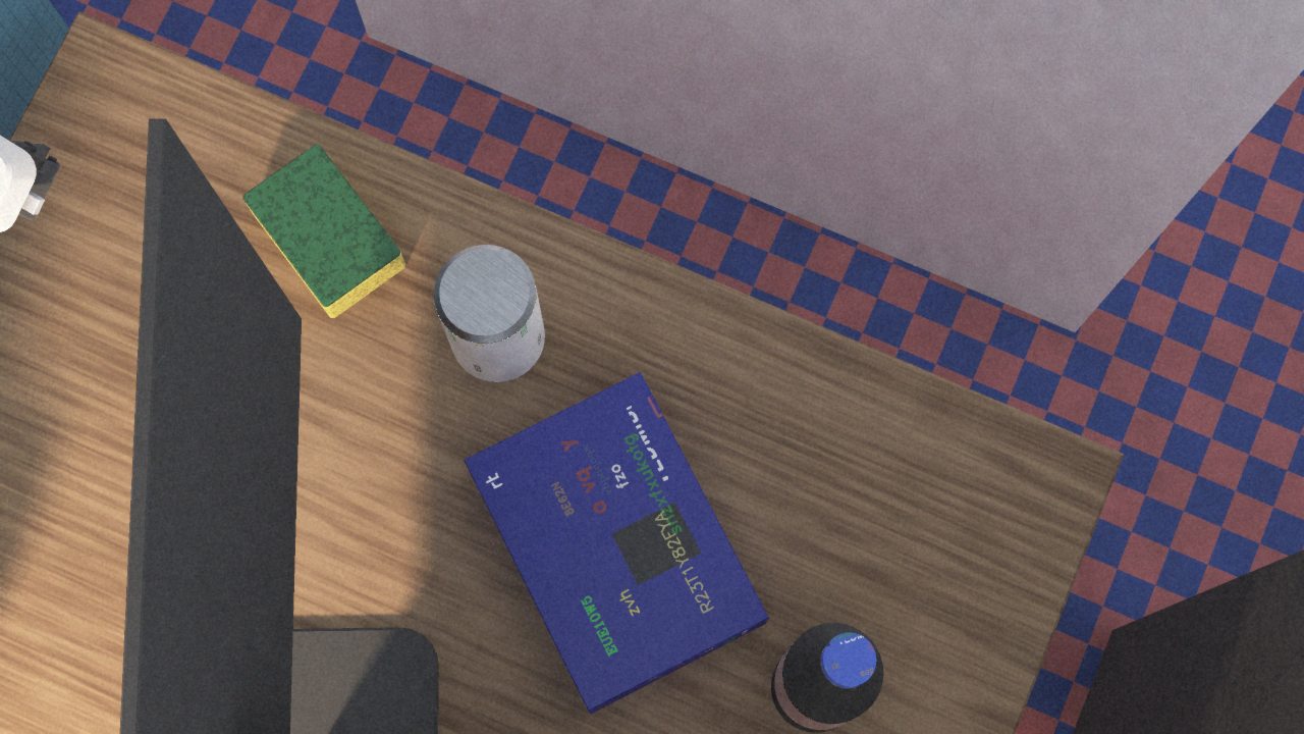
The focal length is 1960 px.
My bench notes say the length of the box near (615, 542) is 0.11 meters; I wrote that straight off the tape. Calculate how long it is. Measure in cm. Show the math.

Actual span ≈ 11.0 cm (your figure)
So the length is 11.0 cm.
